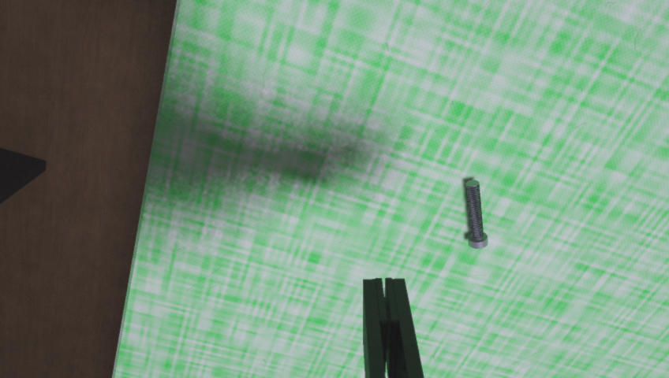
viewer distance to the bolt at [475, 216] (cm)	20.6
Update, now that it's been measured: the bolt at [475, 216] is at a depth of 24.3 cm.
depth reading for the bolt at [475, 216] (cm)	24.3
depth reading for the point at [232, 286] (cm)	27.4
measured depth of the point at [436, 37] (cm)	20.7
